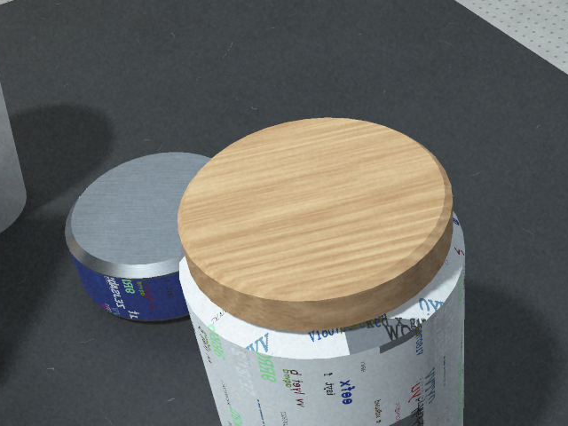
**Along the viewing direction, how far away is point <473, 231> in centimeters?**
41 centimeters.

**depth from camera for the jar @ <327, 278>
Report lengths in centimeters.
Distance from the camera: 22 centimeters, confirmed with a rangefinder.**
22 centimeters.

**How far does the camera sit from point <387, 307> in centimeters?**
22.5 centimeters.

